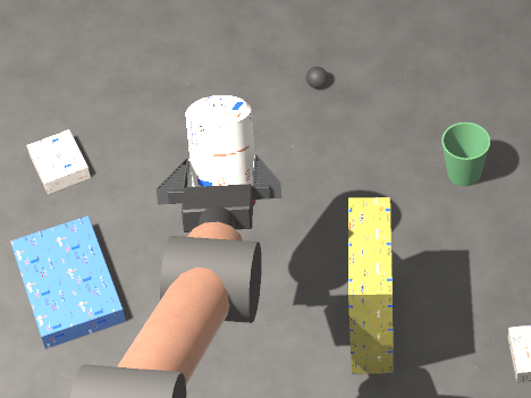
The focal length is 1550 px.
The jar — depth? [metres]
2.01 m.
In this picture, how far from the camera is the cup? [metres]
2.43 m.
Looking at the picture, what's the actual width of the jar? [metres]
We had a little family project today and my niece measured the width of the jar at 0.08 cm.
That 0.08 cm doesn't fit this picture. I'd estimate 0.08 m.
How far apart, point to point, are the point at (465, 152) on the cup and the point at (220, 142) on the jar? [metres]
0.55 m.
